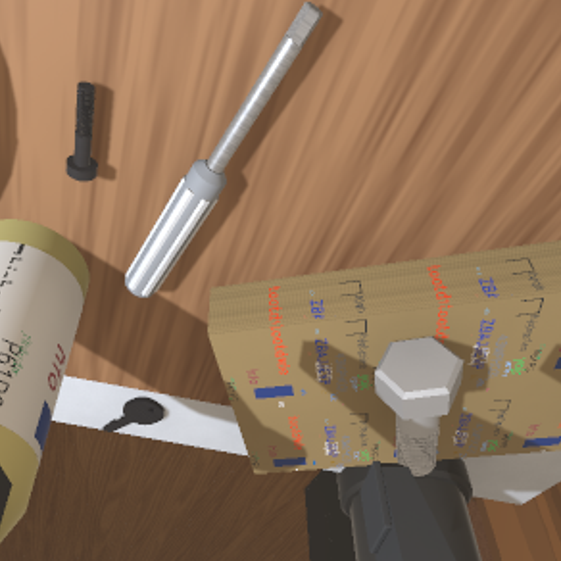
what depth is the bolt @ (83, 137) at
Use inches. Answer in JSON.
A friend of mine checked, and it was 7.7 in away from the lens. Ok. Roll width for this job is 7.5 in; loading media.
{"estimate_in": 7.7}
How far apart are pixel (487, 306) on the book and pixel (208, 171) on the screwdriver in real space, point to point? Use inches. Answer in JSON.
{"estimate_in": 4.9}
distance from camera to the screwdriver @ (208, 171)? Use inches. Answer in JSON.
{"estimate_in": 8}
